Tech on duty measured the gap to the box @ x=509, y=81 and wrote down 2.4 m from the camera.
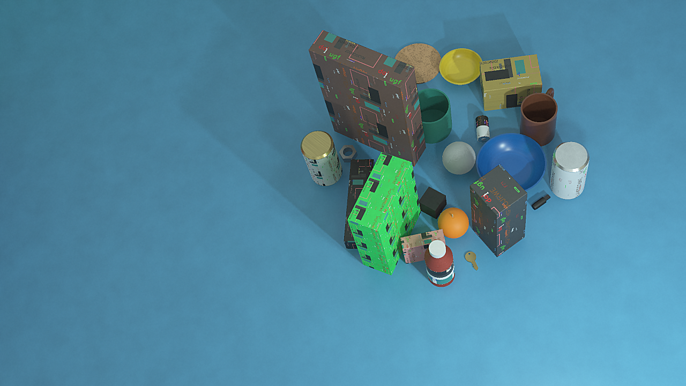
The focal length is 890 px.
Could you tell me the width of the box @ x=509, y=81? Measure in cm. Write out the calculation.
Depth = 240.0 cm (from the question)
Endpoints: (480, 86), (540, 78)
Apparent size = √((540 − 480)² + (86 − 78)²) = 61 px
Physical size = depth × apparent size ÷ focal length = 240.0 × 61 ÷ 890 = 16.4 cm
